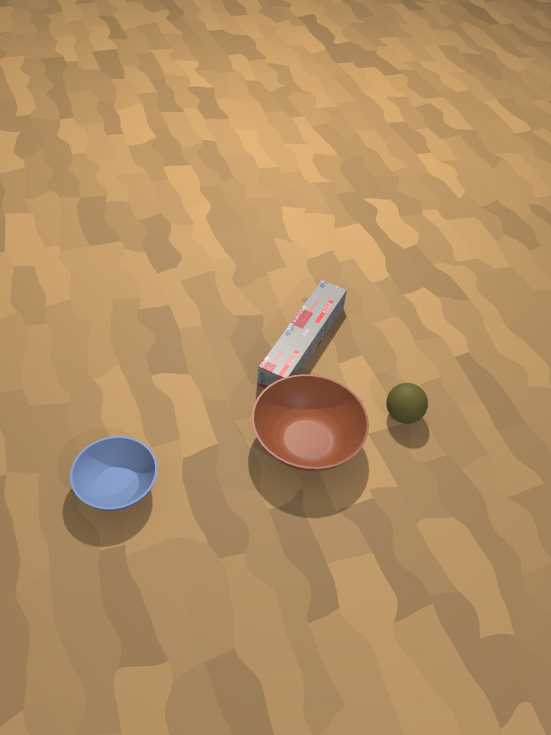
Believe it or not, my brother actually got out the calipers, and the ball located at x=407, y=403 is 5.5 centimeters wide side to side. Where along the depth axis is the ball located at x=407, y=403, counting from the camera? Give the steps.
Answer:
True size = 5.5 cm (your figure)
Endpoints: (387, 403), (427, 403)
Size in the image = 427 - 387 = 40 px
Focal length ~ 670 px
Depth = focal length * true size / size in the image = 670 * 5.5 / 40 = 92.1 cm
